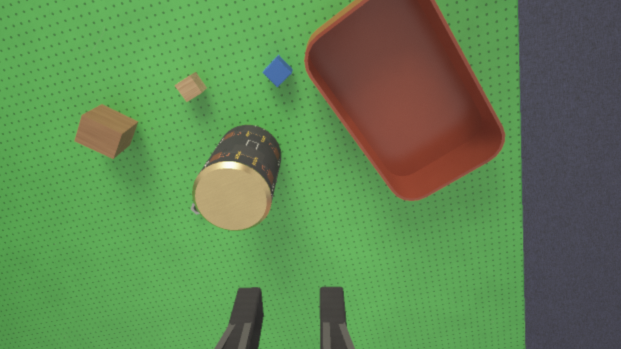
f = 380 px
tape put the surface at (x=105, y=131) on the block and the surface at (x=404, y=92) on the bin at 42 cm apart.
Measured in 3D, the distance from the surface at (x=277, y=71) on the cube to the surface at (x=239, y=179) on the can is 16 cm.
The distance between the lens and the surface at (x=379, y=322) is 75 cm.
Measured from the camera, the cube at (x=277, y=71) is 51 cm away.
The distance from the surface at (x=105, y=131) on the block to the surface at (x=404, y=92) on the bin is 42 cm.
